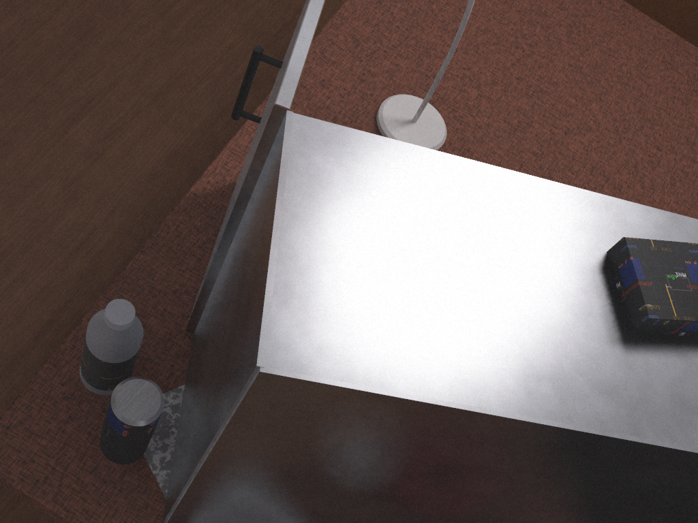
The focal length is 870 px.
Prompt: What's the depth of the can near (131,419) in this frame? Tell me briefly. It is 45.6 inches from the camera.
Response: The depth is 45.6 inches.

